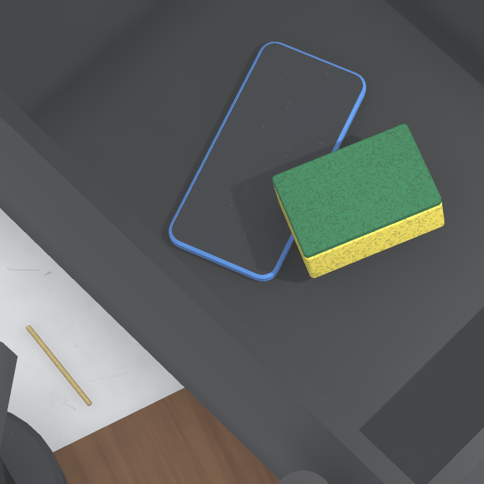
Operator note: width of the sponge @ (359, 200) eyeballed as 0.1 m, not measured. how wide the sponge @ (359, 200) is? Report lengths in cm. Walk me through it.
Depth ≈ 121.6 cm
Endpoints: (290, 228), (429, 172)
Span in the image = √((429 - 290)² + (228 - 172)²) = 150 px
Focal length ≈ 2000 px
True span = depth × span in the image / focal length = 121.6 × 150 / 2000 = 9.1 cm
